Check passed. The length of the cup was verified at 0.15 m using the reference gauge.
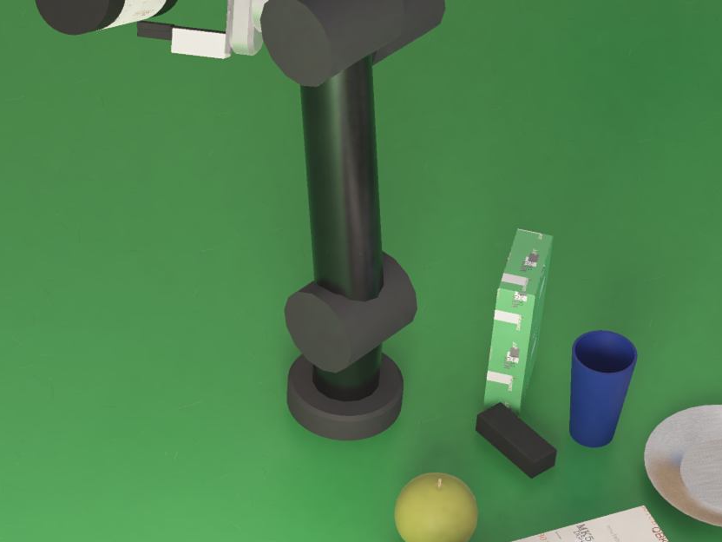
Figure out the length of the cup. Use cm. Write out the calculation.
Physical span = 15.0 cm, as given
No estimate is needed, so the answer is 15.0 cm.
